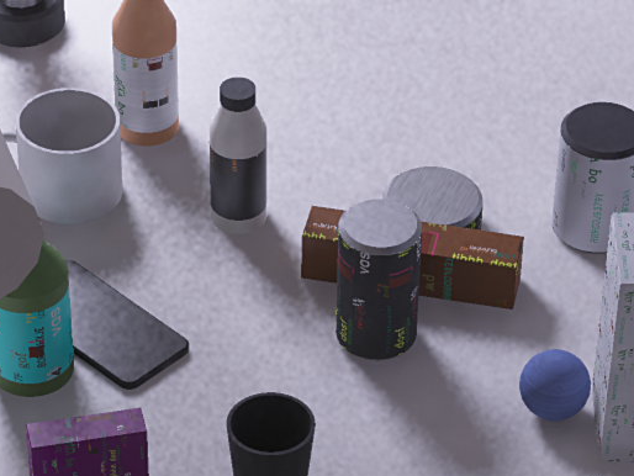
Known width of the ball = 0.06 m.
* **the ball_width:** 0.06 m
